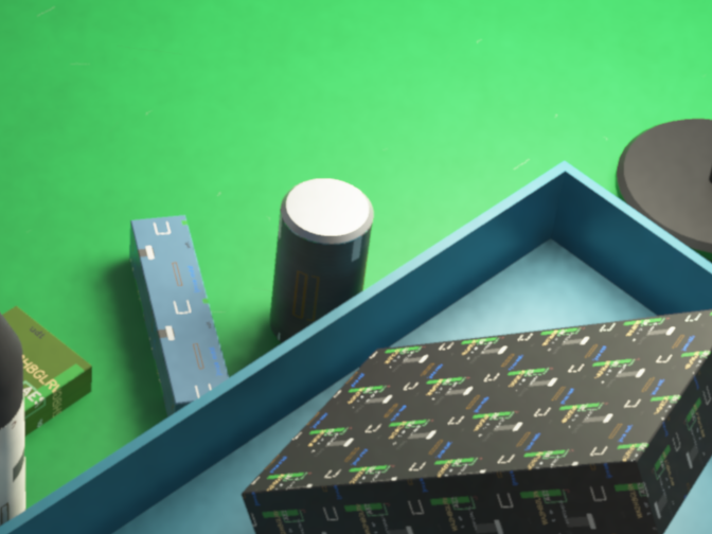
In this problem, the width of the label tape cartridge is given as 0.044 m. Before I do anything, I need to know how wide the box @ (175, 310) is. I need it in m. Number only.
0.05
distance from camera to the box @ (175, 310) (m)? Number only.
1.62
